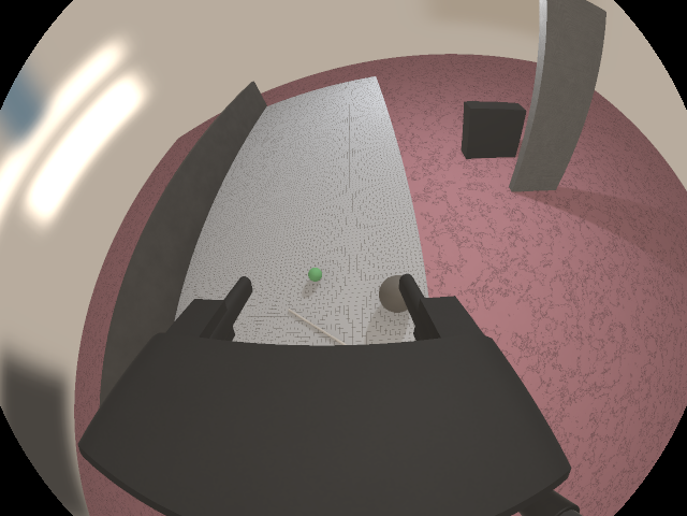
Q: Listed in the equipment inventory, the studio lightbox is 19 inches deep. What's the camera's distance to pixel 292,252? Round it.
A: 21 inches
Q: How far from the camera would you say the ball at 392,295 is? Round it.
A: 14 inches
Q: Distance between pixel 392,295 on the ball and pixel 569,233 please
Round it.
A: 54 inches
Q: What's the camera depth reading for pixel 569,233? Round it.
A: 35 inches
